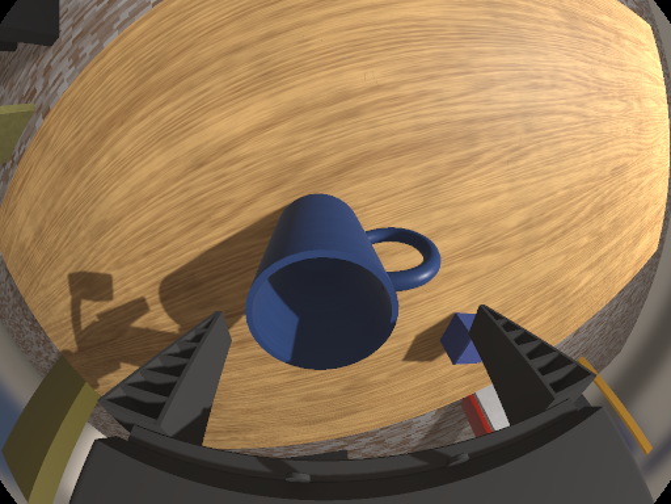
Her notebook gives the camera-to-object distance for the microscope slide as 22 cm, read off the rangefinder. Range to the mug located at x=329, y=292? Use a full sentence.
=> The range from the camera to the mug located at x=329, y=292 is 17.5 cm.
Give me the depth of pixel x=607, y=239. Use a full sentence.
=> The camera sees pixel x=607, y=239 at a depth of 22.9 cm.
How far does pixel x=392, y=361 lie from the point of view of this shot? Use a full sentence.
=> Relative to the camera, pixel x=392, y=361 sits at a depth of 26.4 cm.
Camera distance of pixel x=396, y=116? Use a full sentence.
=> Along the camera's viewing axis, pixel x=396, y=116 is 16 cm out.
